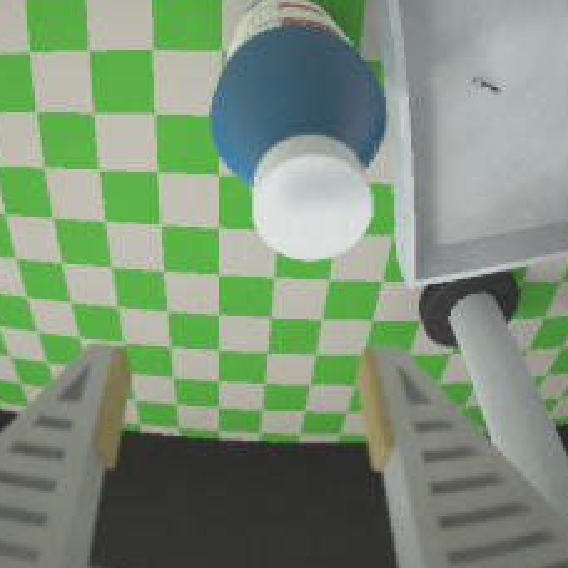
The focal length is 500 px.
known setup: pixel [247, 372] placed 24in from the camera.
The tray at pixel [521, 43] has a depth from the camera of 14in.
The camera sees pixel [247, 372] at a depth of 24in.
